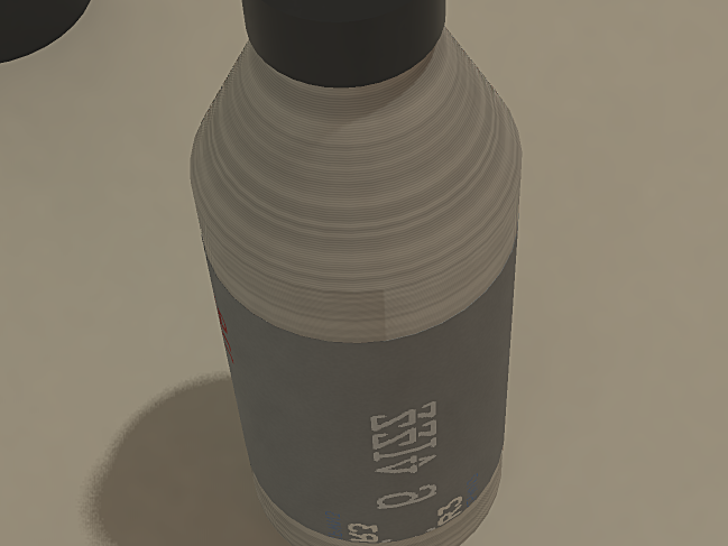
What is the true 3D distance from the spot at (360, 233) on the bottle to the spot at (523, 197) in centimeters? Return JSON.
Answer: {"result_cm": 15.2}
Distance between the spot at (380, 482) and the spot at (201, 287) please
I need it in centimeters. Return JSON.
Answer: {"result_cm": 9.7}
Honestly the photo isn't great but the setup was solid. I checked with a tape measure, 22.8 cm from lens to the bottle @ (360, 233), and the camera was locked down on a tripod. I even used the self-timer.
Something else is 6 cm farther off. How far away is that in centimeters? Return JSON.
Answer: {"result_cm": 28.8}
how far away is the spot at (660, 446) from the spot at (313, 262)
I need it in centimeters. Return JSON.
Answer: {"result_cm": 12.7}
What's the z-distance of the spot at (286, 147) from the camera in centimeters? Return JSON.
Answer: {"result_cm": 22.4}
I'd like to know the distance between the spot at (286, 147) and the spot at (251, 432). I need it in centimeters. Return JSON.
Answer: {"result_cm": 8.3}
